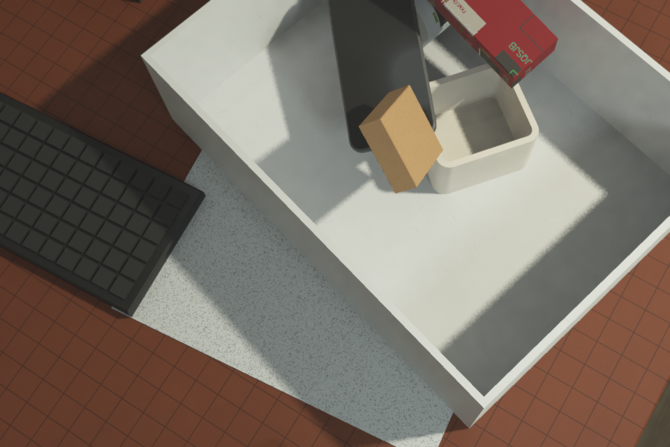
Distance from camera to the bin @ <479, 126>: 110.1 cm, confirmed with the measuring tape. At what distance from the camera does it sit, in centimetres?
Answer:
110.1 cm
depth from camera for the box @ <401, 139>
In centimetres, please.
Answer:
93.4 cm
